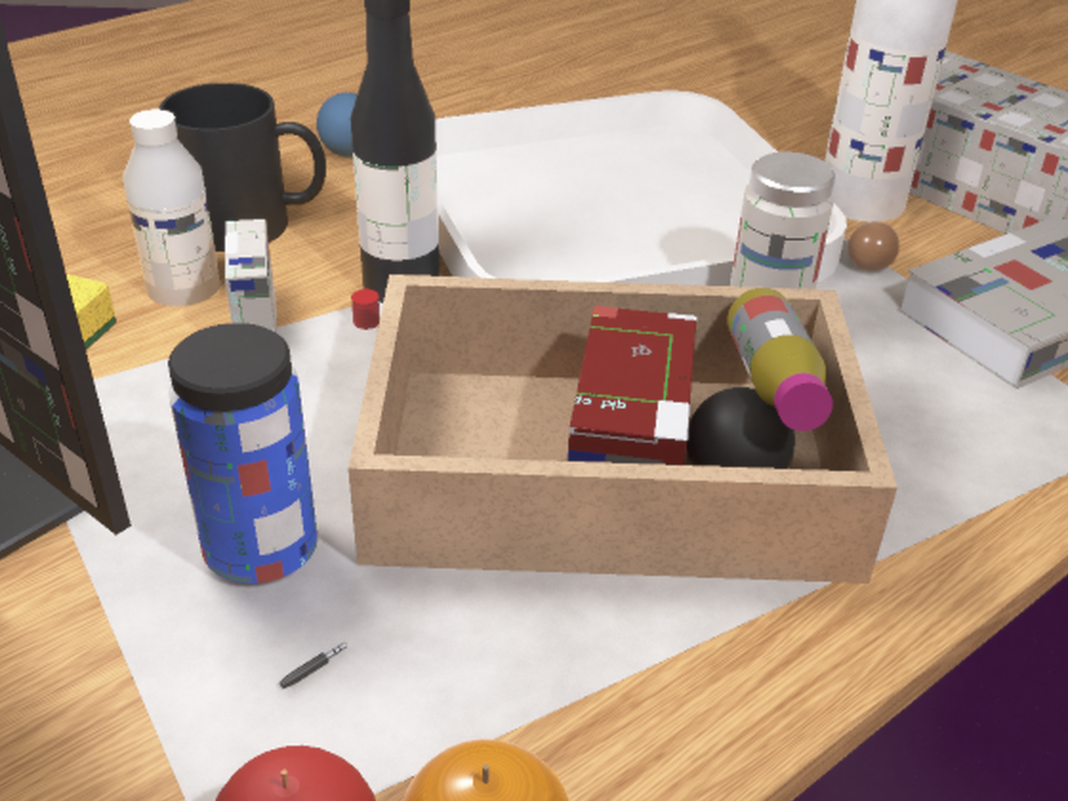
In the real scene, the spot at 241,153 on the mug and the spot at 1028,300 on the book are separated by 598 millimetres, point to point.
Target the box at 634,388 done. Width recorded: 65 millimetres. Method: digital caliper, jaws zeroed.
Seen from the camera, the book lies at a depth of 885 millimetres.
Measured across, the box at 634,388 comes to 65 millimetres.
